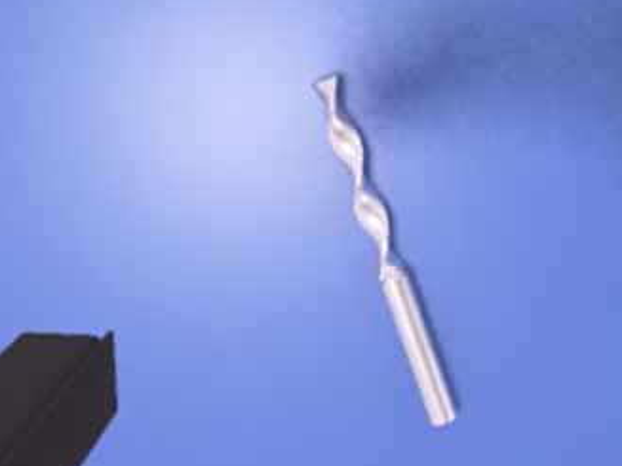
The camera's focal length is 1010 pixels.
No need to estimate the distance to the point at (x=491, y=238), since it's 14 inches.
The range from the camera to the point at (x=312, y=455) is 15.2 inches.
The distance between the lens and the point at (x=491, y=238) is 14 inches.
